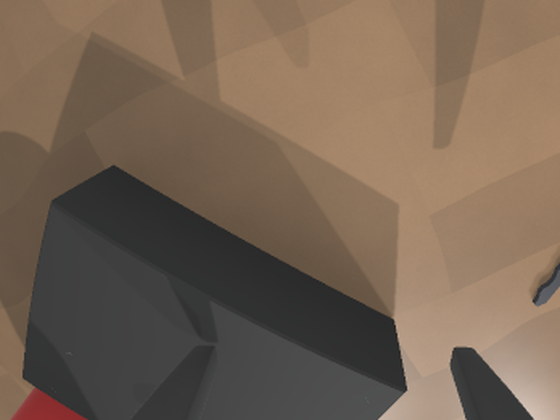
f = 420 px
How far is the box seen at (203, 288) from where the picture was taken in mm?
113

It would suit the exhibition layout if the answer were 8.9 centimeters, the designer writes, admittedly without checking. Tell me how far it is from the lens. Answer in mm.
113

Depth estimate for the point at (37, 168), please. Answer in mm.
150

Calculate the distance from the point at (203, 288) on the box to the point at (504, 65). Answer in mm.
115

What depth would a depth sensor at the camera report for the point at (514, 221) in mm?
133

